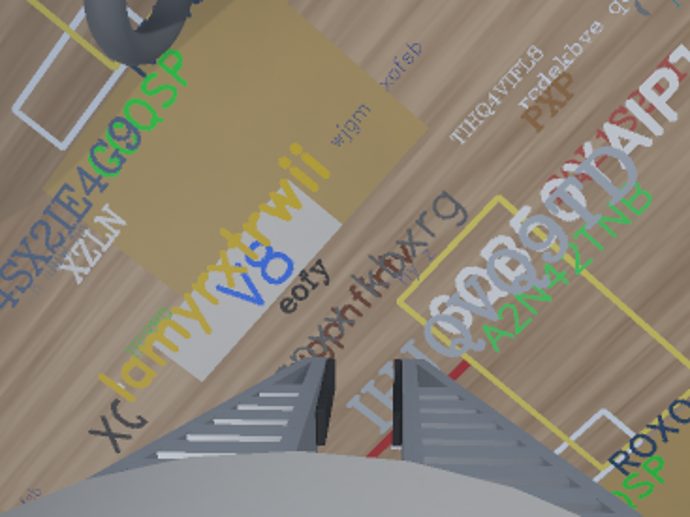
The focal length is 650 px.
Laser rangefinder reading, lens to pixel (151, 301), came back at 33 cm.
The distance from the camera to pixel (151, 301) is 33 cm.
